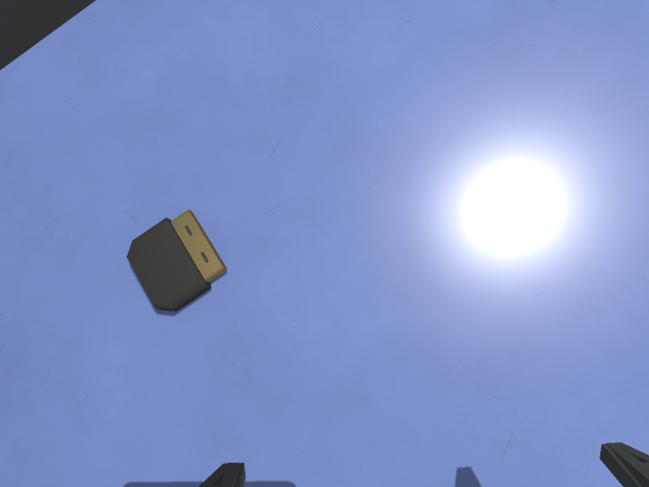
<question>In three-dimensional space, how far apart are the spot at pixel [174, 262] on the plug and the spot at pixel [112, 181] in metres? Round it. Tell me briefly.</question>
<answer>Just about 0.06 m.</answer>
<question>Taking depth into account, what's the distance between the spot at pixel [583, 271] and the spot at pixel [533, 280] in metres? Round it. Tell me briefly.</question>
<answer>Looks like 0.02 m.</answer>
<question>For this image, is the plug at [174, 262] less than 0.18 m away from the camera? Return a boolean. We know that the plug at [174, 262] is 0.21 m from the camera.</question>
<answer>False</answer>
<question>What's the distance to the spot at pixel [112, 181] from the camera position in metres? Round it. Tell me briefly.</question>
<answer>The depth is 0.23 m.</answer>
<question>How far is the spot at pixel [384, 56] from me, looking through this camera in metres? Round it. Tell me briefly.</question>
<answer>It's 0.23 m away.</answer>
